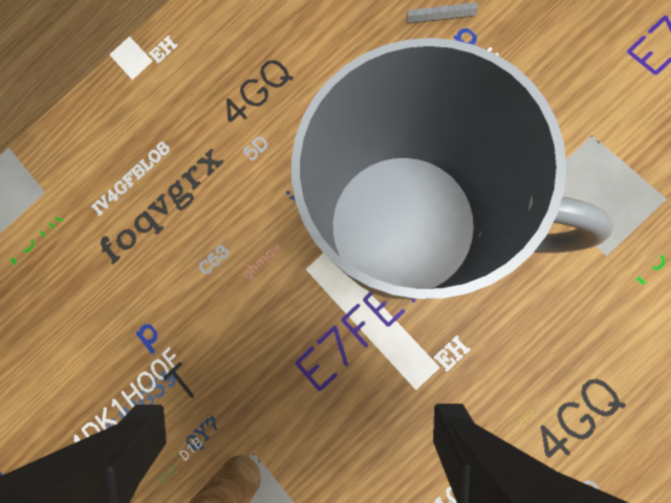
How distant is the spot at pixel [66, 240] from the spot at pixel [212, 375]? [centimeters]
13.7
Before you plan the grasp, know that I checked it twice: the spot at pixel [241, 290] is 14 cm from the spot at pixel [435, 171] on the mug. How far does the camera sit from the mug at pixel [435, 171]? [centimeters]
23.7
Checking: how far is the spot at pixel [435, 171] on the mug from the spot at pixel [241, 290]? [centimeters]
14
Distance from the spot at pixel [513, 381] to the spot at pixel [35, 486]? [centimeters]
22
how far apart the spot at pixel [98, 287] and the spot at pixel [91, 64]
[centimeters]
98.2
